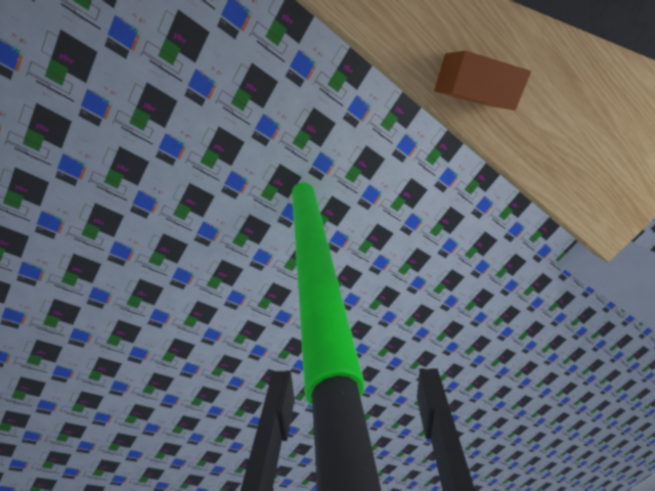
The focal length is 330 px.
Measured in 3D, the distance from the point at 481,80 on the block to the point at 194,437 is 2203 millimeters.
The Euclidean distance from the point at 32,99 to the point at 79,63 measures 191 millimeters.
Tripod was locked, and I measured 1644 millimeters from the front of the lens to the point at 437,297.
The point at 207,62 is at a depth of 1088 millimeters.
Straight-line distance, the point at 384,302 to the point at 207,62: 1222 millimeters.
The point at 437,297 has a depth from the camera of 1644 millimeters.
